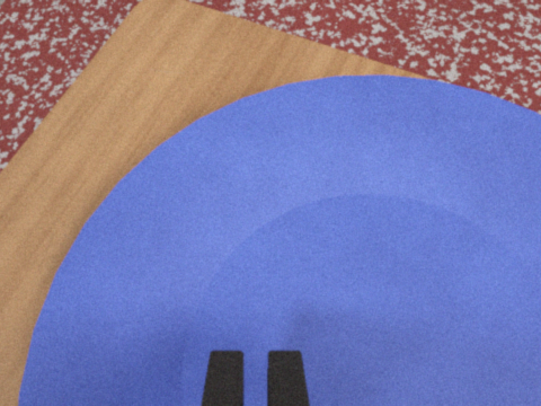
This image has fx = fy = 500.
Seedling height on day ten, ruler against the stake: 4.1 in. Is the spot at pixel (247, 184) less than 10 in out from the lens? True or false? True.
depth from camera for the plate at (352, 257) 7.7 in.
